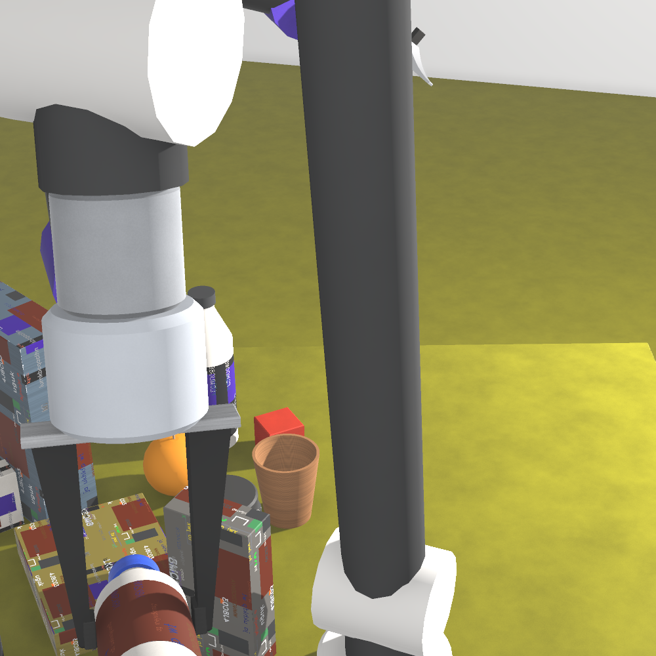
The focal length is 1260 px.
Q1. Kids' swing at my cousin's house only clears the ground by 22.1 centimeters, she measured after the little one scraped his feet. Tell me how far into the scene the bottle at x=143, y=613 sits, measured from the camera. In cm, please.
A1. 63.2 centimeters

